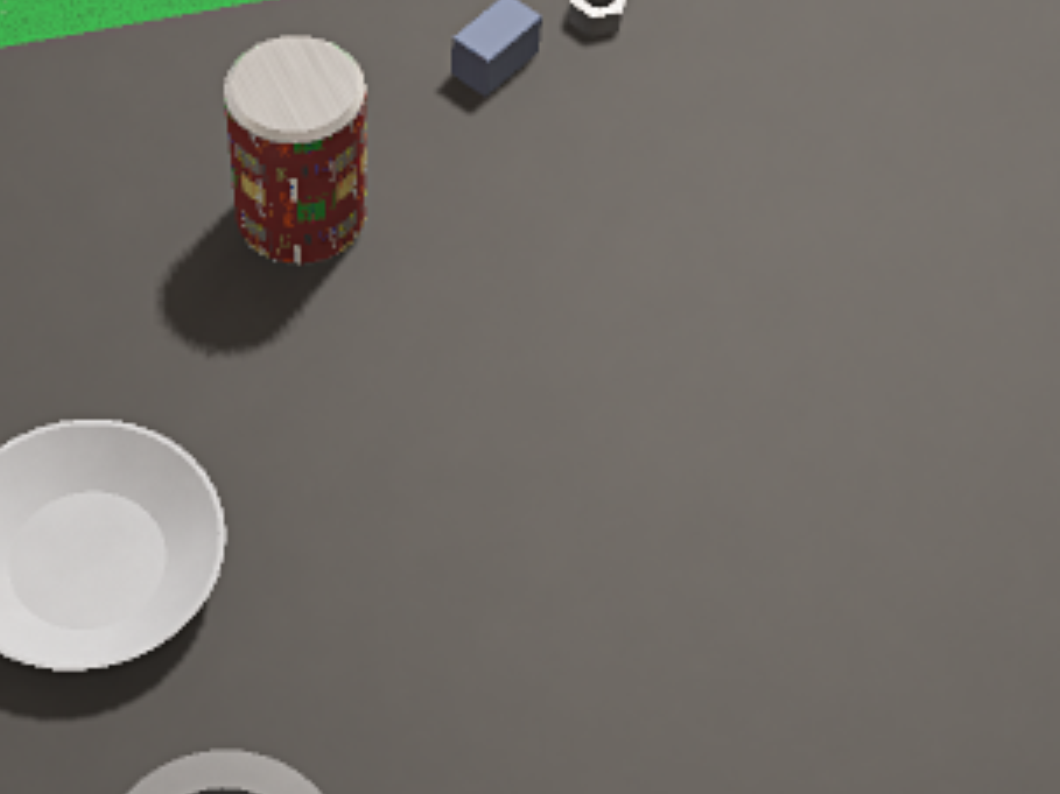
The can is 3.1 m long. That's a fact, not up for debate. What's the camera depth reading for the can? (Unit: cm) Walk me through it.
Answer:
3.1 m can't be right, so I'll go by the picture.
True span ≈ 12.4 cm
Opposite edges: (291, 36), (300, 263)
Apparent span = √((300 - 291)² + (263 - 36)²) = 227 px
Focal length ≈ 1890 px
Depth = focal length × true span / apparent span = 1890 × 12.4 / 227 = 103.2 cm
